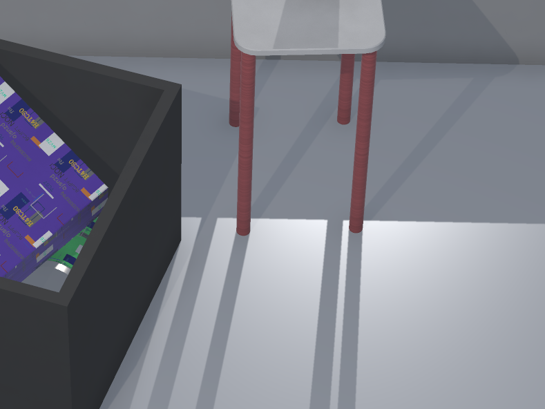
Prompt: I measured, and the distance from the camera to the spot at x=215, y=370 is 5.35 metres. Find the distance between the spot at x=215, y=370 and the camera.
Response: 5.35 metres.

